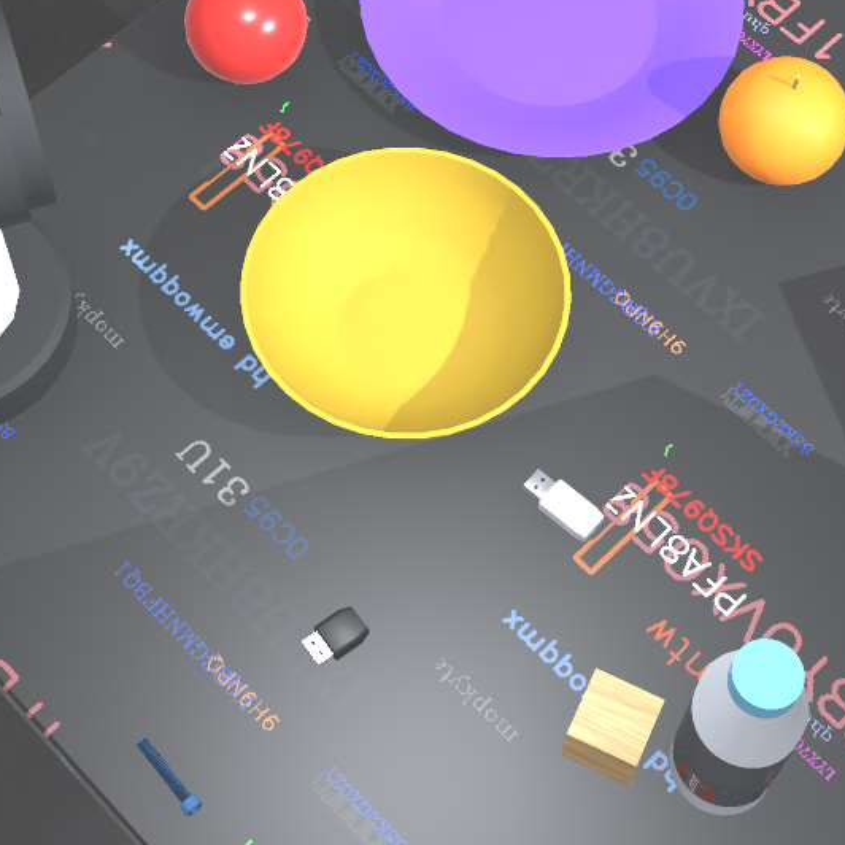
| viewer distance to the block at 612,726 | 94.5 centimetres |
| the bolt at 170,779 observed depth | 96.2 centimetres |
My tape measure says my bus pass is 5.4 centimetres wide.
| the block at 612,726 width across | 3.4 centimetres |
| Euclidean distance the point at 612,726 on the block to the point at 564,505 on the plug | 12.2 centimetres |
